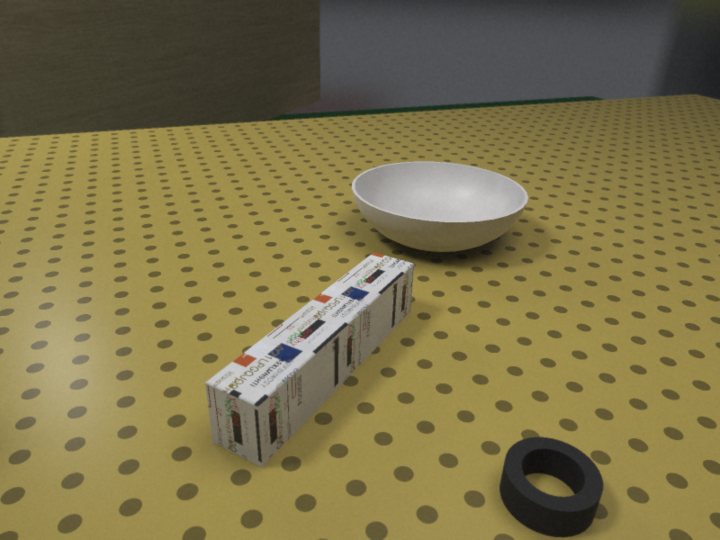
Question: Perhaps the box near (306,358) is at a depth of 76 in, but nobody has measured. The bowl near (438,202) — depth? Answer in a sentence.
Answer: It's 25.7 in away.

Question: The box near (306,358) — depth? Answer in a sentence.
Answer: Its depth is about 13.1 in.

